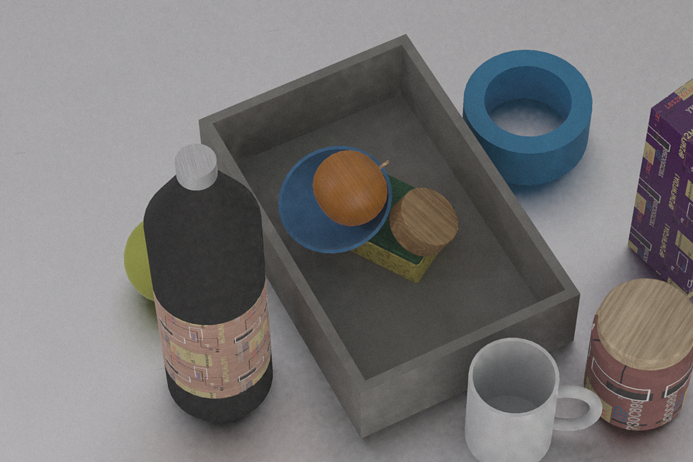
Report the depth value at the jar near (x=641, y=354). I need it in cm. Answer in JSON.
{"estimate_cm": 178}

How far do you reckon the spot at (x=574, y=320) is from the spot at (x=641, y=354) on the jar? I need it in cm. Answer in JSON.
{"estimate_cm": 12}

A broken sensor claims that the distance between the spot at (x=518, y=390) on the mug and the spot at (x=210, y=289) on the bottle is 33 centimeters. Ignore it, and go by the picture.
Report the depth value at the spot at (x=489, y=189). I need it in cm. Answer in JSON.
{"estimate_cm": 193}

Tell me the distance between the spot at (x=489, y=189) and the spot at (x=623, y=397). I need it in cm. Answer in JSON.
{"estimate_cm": 22}

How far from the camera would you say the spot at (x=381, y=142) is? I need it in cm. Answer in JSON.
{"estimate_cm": 202}

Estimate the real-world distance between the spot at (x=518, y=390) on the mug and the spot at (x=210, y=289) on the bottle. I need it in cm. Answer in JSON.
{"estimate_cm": 31}

